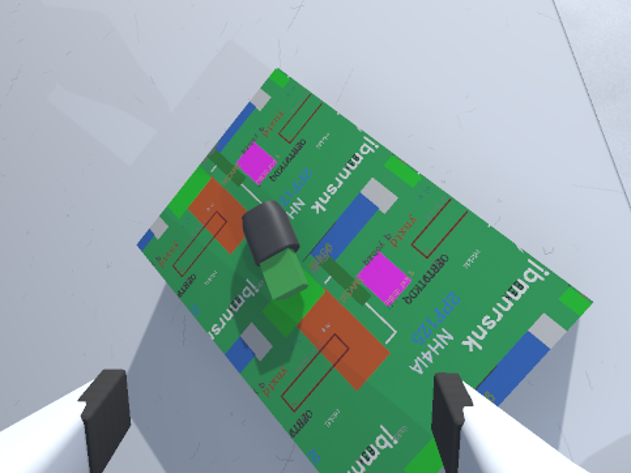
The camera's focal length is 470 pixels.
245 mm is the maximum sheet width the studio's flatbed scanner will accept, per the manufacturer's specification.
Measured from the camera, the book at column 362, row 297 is 196 mm away.
